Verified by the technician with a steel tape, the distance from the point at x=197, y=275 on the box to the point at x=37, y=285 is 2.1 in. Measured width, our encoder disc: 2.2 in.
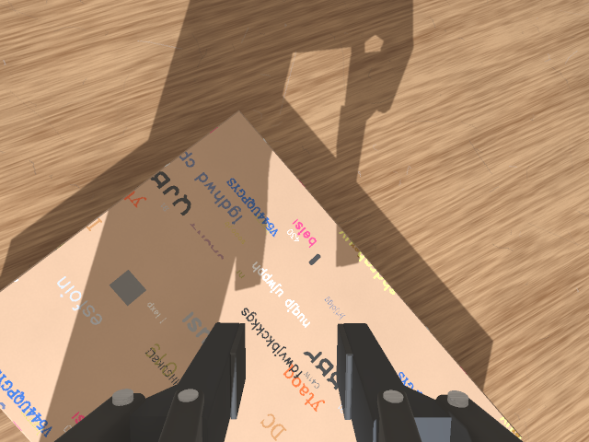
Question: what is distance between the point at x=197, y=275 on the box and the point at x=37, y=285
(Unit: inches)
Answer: 2.1 in

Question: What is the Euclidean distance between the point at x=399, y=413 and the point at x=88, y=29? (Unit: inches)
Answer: approx. 7.8 in

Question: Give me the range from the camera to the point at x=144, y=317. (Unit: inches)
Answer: approx. 5.6 in

